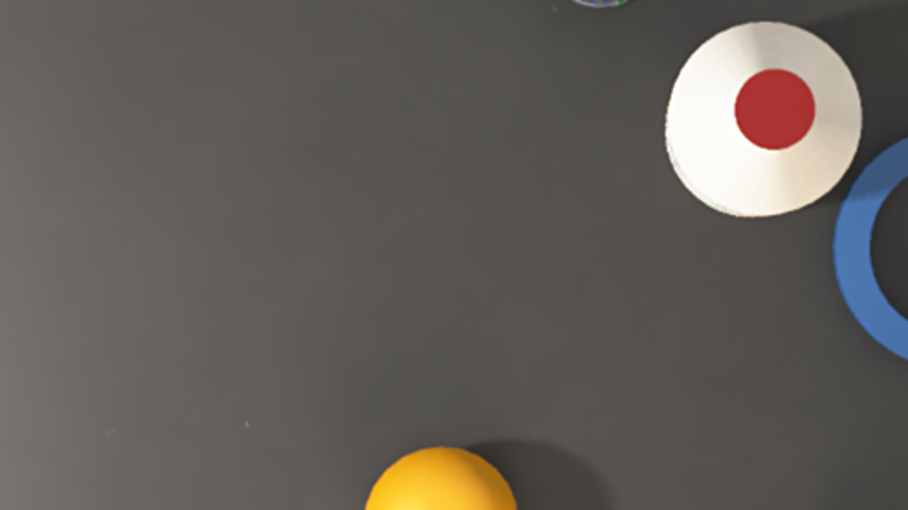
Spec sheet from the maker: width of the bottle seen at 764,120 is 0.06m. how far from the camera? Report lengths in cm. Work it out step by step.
Physical size ≈ 6.0 cm (given)
Opposite edges: (666, 119), (861, 119)
Size in the image = 861 − 666 = 195 px
Focal length ≈ 4440 px
Depth = focal length × physical size ÷ size in the image = 4440 × 6.0 ÷ 195 = 136.6 cm
